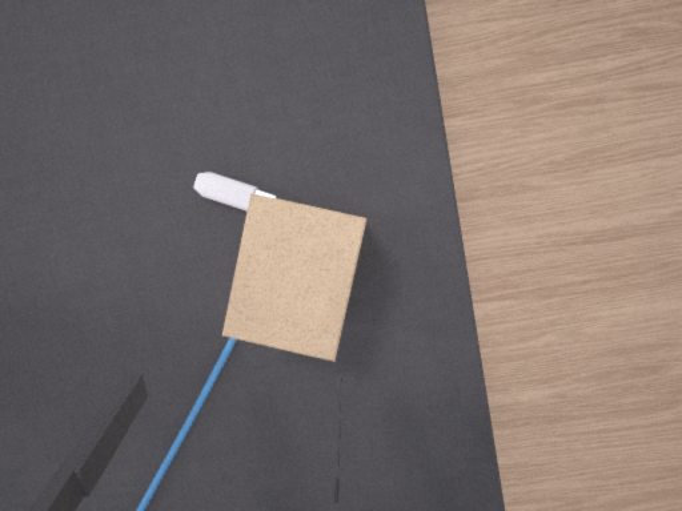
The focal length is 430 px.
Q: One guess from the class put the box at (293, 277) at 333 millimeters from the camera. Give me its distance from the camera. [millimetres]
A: 174 millimeters
